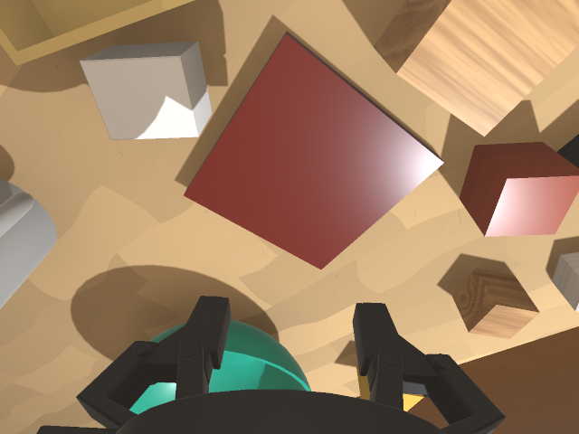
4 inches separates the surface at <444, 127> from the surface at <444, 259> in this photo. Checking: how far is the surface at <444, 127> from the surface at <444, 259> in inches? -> 4 inches
